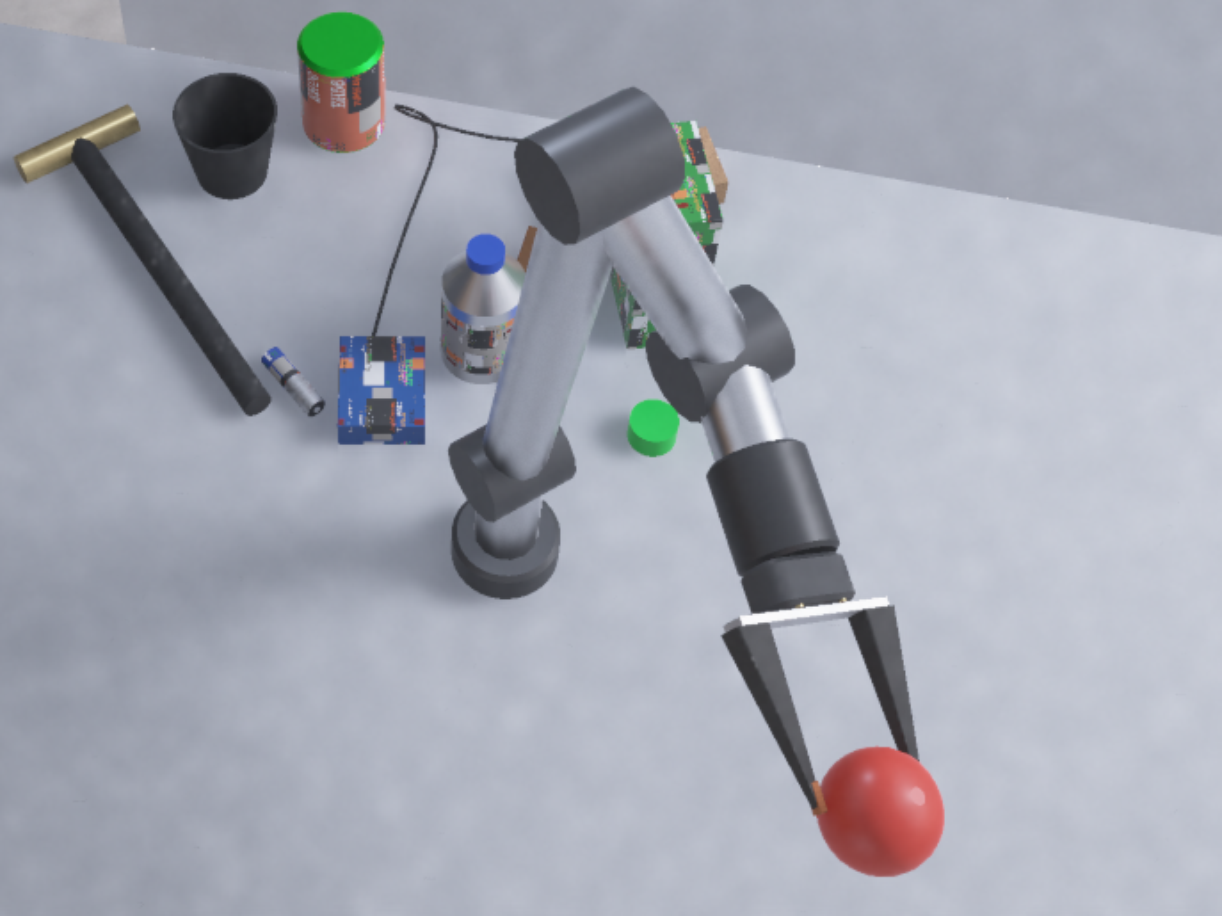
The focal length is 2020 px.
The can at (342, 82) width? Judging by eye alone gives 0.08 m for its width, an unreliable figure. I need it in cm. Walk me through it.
Distance from the camera ~ 172.3 cm
Opposite edges: (300, 83), (383, 81)
Size in the image = sqrt((383 - 300)**2 + (83 - 81)**2) = 83 px
Actual size = distance from the camera * size in the image / focal length = 172.3 * 83 / 2020 = 7.1 cm
